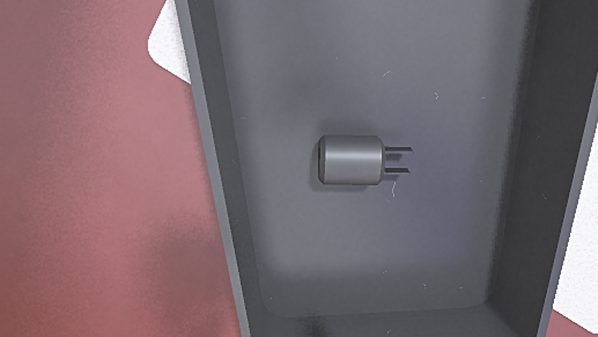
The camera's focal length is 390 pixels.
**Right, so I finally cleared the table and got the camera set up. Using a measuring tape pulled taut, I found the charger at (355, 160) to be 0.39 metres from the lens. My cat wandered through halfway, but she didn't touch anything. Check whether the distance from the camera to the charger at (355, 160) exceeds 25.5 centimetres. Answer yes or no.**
yes

